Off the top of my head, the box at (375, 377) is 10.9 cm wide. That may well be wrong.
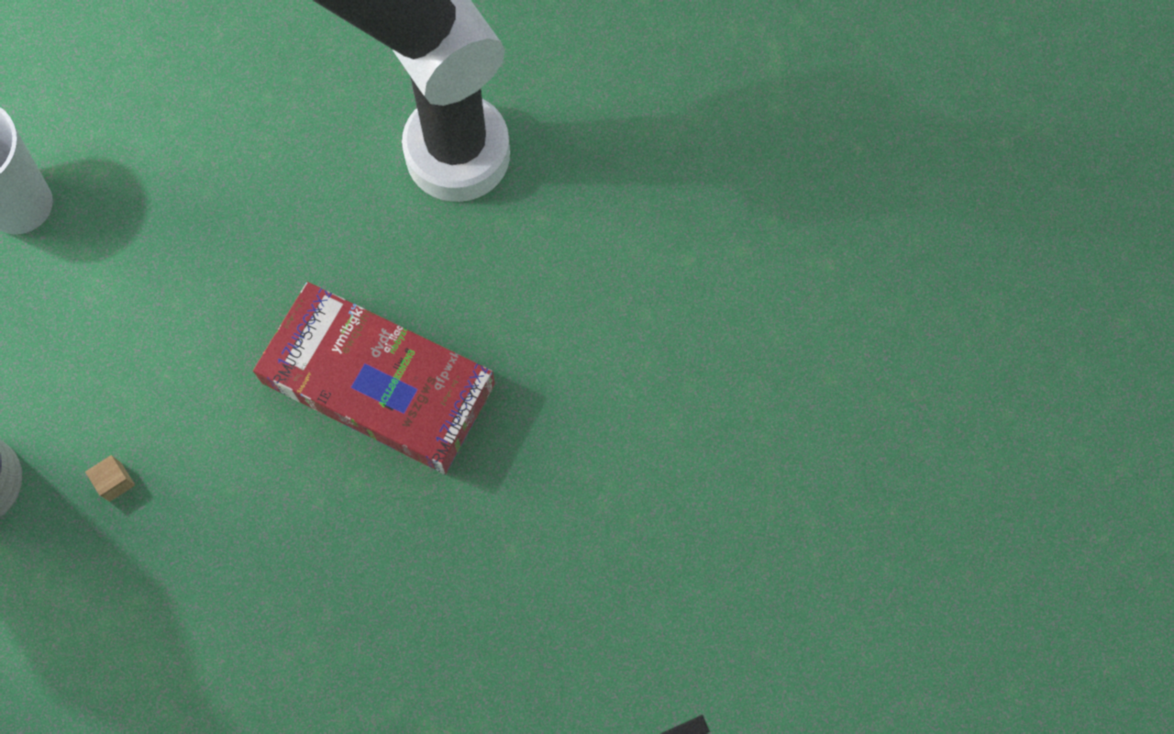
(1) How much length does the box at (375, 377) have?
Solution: Approximately 17.4 cm
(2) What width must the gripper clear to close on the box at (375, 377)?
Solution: Approximately 9 cm
